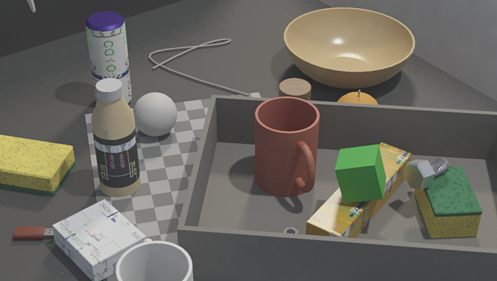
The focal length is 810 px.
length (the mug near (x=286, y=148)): 12.4 cm
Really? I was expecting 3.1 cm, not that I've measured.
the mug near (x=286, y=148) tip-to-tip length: 12.4 cm
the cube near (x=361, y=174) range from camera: 90.9 cm
